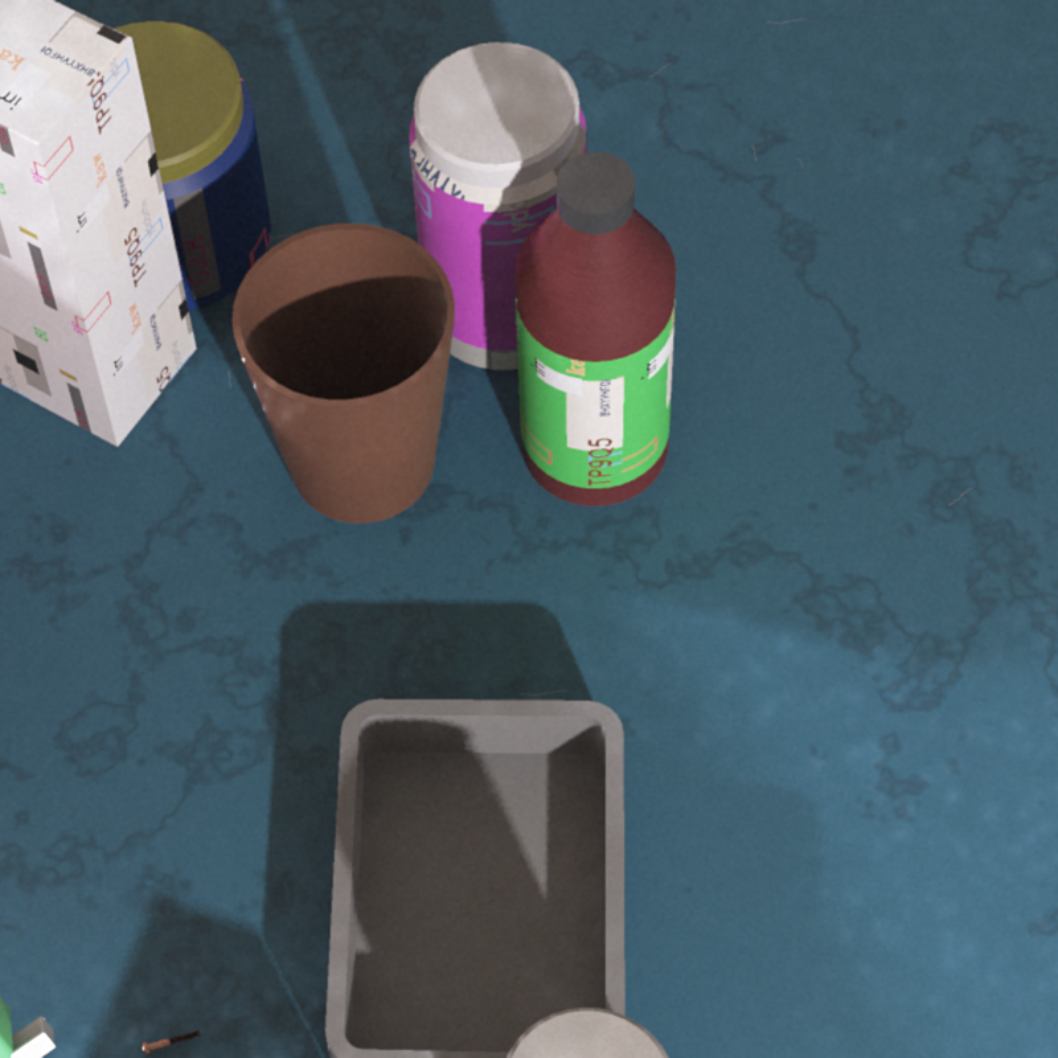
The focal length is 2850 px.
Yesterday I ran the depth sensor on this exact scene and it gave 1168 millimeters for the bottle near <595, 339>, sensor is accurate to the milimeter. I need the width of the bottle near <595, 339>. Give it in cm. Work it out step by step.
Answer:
Distance from the camera = 116.8 cm (from the question)
Edge pixels: (517, 329), (673, 329)
Size in pixels = 673 - 517 = 156 px
Real size = distance from the camera × size in pixels / focal length = 116.8 × 156 / 2850 = 6.4 cm
